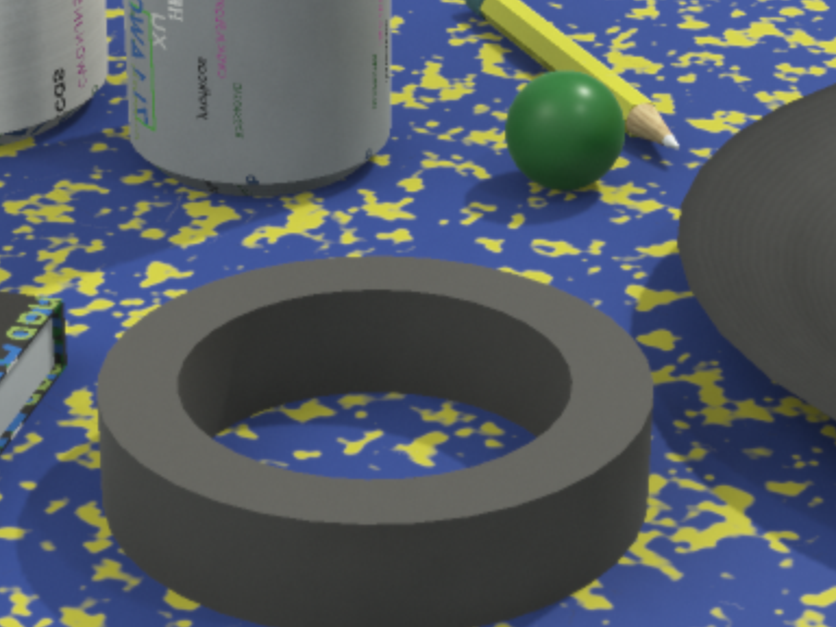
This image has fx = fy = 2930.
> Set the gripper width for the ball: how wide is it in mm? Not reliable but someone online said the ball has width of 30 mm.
approx. 27 mm
